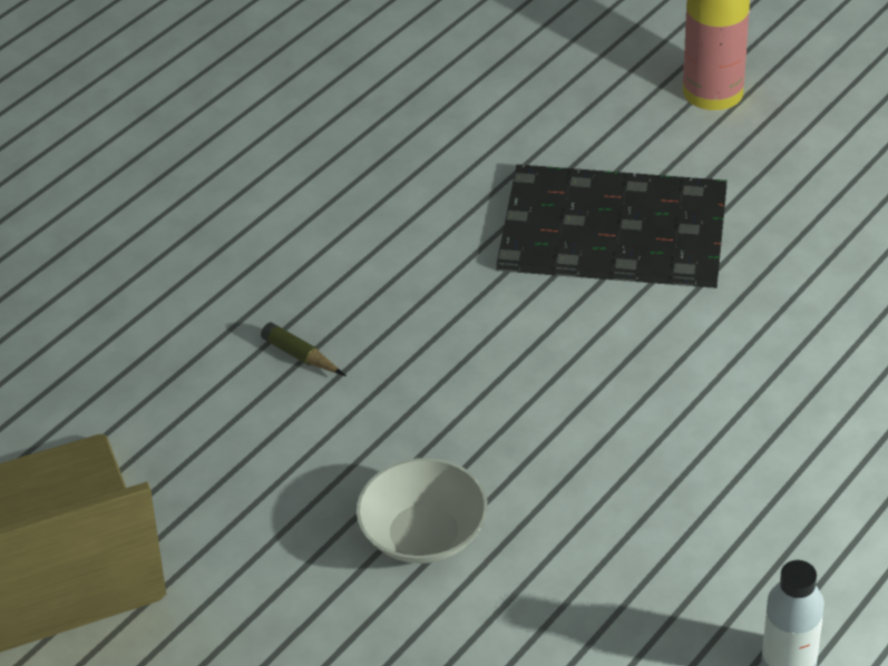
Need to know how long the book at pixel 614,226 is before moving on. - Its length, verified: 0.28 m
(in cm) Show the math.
Real span ≈ 28.0 cm, as given
No estimate is needed, so the answer is 28.0 cm.
